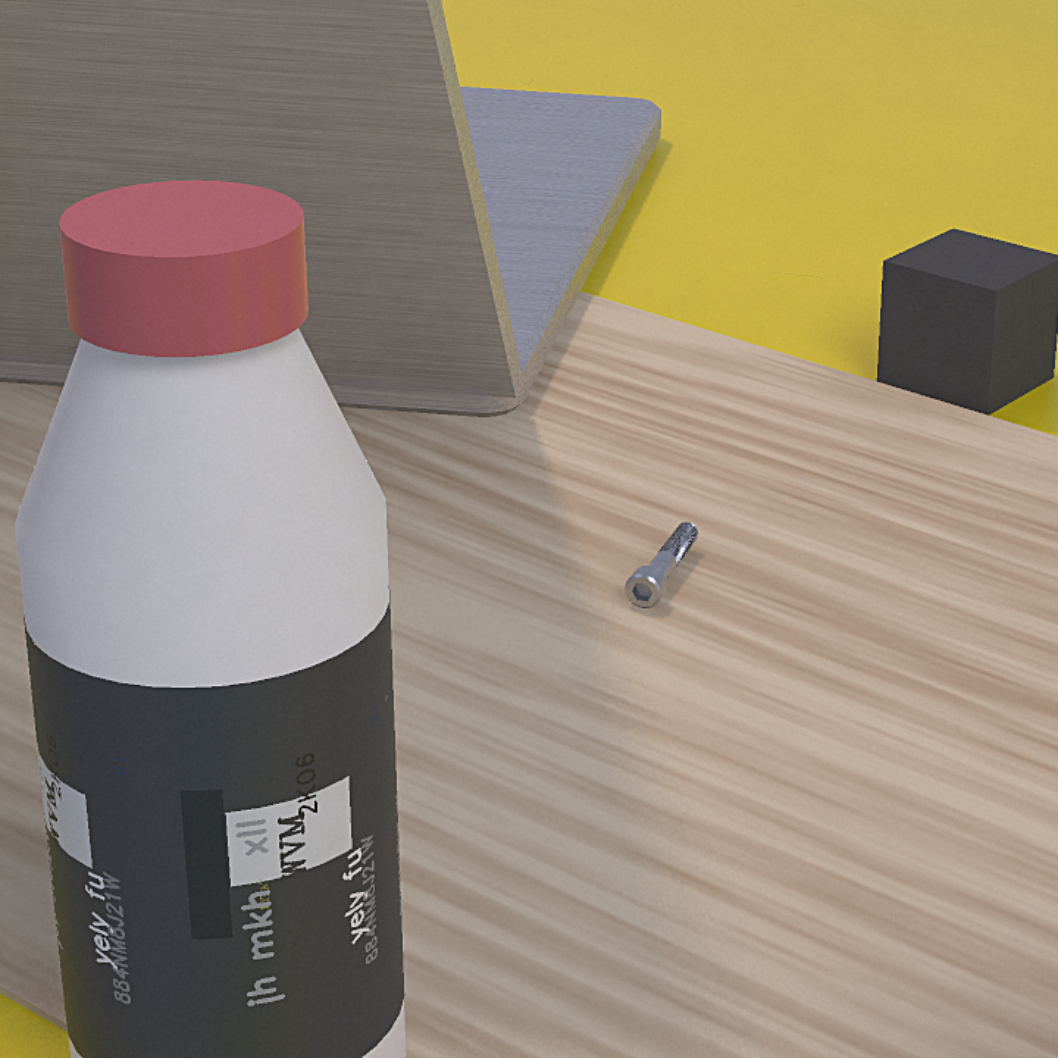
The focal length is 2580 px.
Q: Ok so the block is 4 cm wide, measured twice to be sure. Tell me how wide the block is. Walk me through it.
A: Actual size = 4.0 cm (your figure)
No estimate is needed, so the answer is 4.0 cm.
